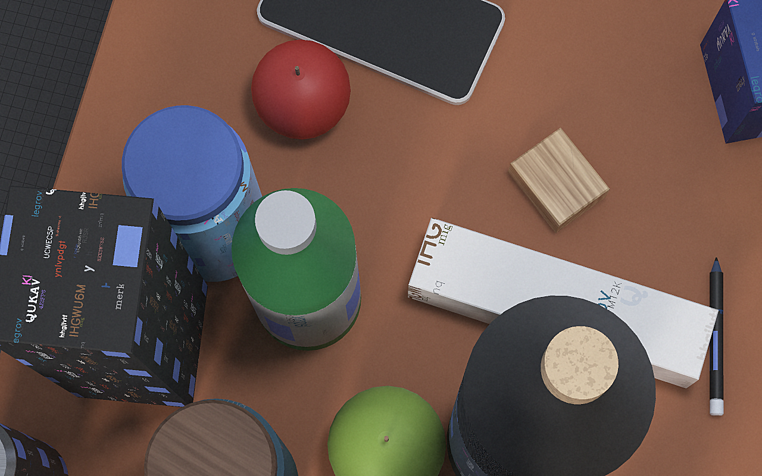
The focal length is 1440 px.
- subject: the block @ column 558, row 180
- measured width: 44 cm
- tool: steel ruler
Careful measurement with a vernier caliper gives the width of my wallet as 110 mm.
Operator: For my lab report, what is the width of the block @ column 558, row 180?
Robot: That 44 cm doesn't fit this picture. I'd estimate 44 mm.
